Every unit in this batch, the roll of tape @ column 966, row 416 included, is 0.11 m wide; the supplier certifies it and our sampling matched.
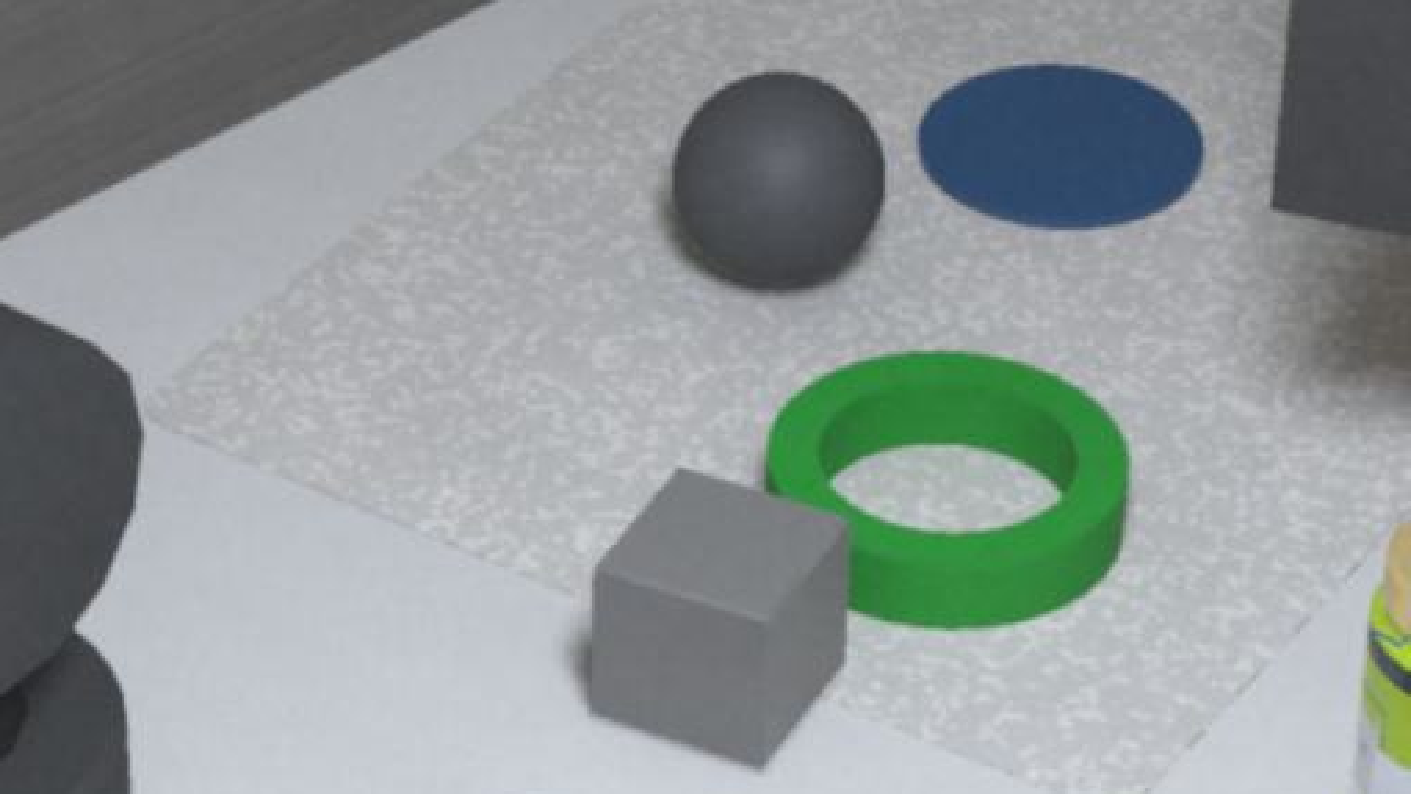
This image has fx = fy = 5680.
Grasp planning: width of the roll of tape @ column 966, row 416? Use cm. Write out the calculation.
True size ≈ 11.0 cm, as given
No estimate is needed, so the answer is 11.0 cm.
